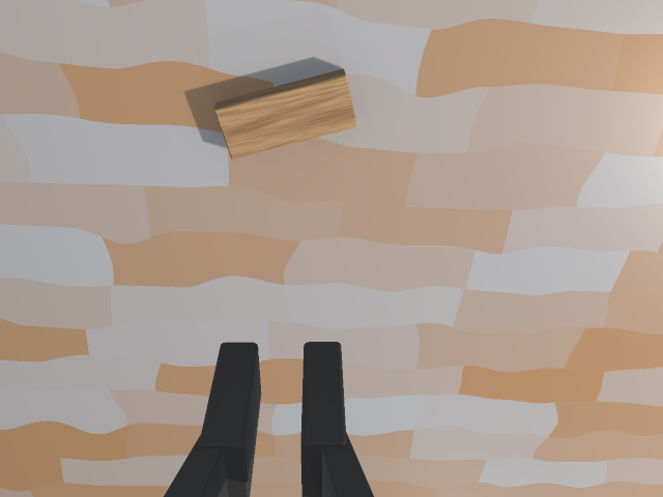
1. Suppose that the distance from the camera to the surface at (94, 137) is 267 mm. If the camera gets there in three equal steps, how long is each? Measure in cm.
8.9
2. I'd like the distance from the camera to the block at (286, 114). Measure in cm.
25.6
